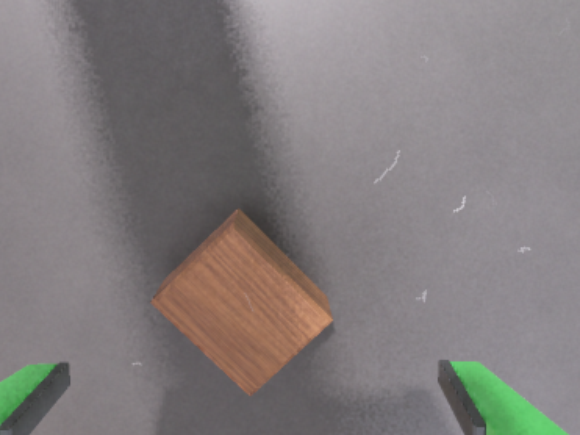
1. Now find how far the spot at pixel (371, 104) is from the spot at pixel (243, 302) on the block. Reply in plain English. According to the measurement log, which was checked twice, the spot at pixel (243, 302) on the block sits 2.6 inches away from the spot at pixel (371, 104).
Using the given value, 2.6 inches.
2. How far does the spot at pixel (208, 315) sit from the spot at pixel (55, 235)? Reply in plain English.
It comes to 2.1 inches.
